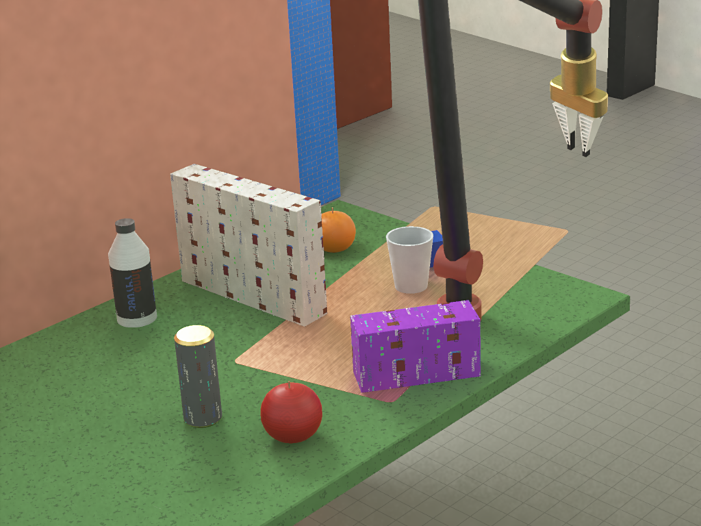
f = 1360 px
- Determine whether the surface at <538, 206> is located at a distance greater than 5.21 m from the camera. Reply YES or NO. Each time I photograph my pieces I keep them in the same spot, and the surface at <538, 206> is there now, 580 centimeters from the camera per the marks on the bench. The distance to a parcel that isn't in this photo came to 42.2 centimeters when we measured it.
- YES
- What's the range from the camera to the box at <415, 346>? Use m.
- 2.61 m
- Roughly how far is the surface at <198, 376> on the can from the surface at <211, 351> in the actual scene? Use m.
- 0.05 m
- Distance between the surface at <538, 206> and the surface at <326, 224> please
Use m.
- 2.77 m
